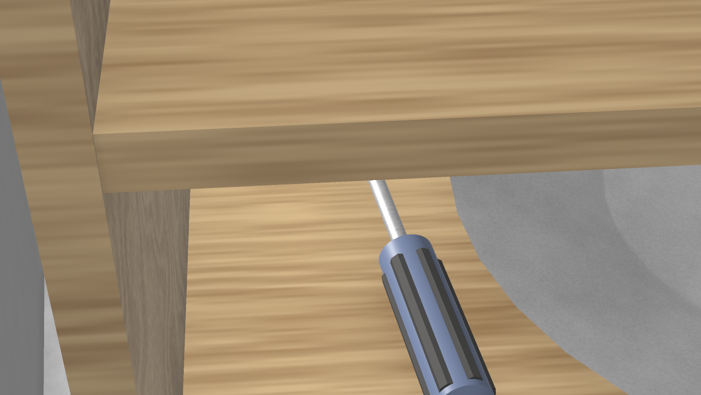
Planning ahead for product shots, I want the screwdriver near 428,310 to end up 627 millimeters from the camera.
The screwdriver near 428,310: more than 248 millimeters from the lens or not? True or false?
True
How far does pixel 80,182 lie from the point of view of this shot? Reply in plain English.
Roughly 213 millimeters.
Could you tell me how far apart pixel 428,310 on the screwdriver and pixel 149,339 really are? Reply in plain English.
About 102 millimeters, straight-line.
